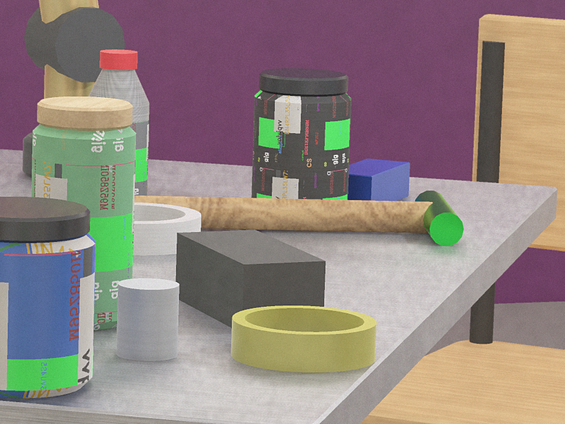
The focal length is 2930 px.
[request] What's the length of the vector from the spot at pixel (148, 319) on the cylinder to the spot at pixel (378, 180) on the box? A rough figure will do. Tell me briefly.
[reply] Around 0.6 metres.
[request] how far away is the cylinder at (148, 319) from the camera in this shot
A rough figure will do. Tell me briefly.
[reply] 1.8 metres from the camera.
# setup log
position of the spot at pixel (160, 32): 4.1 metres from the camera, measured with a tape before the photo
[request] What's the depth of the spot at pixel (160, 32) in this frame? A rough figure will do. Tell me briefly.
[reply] Depth: 4.1 metres.
